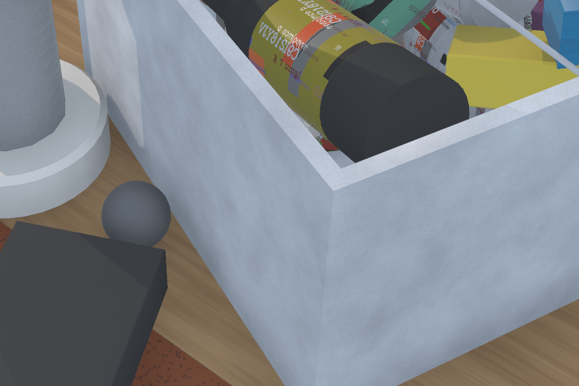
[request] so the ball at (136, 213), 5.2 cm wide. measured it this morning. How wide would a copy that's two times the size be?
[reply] 10.4 cm
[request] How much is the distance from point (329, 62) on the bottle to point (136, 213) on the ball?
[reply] 19.8 cm
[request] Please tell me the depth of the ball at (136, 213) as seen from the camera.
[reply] 80.5 cm
